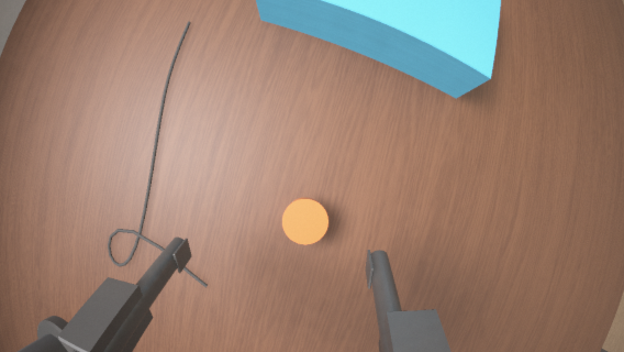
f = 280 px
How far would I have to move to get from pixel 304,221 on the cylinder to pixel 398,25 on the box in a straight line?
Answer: ~0.153 m
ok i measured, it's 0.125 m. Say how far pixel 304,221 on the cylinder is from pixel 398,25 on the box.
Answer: 0.125 m
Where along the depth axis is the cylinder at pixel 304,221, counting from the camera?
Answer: ~0.16 m
